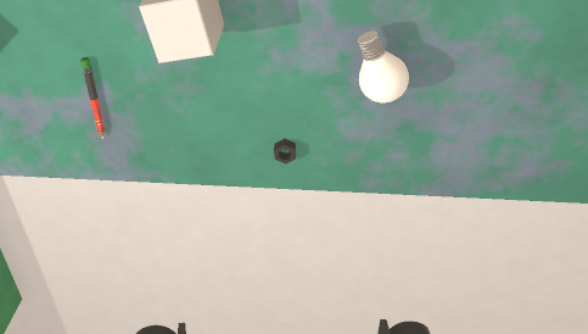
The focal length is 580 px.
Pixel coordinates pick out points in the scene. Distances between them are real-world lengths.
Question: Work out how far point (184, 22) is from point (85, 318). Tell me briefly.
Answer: Looks like 2037 millimeters.

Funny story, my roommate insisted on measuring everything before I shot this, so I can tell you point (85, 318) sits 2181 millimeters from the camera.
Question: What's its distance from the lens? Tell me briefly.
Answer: Depth: 2181 millimeters.

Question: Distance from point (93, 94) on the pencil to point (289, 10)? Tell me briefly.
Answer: 192 millimeters

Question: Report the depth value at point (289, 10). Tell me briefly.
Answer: Depth: 450 millimeters.

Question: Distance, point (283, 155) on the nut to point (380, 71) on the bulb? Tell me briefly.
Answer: 136 millimeters

